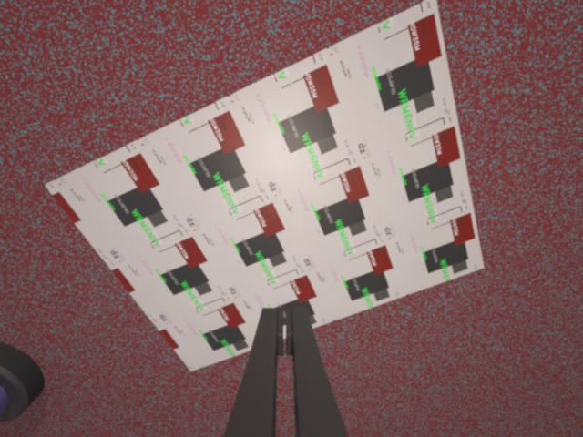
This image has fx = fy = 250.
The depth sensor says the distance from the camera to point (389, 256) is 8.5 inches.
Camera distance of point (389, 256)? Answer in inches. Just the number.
8.5

